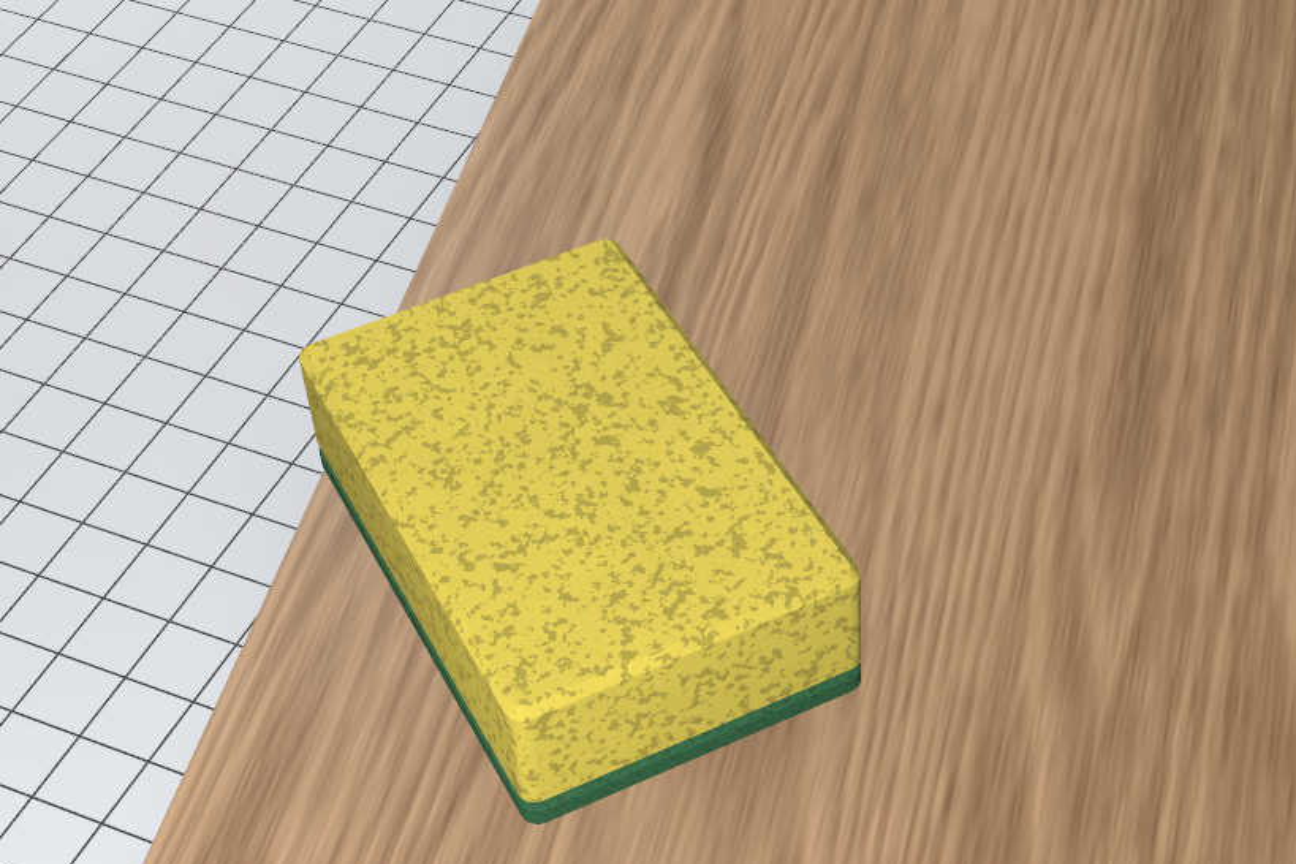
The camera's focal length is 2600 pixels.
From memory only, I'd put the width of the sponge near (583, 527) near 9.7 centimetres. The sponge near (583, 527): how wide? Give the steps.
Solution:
Distance ≈ 52.5 cm
Edge pixels: (409, 615), (750, 421)
Size in pixels = √((750 − 409)² + (615 − 421)²) = 392 px
True size = distance × size in pixels / focal length = 52.5 × 392 / 2600 = 7.9 cm
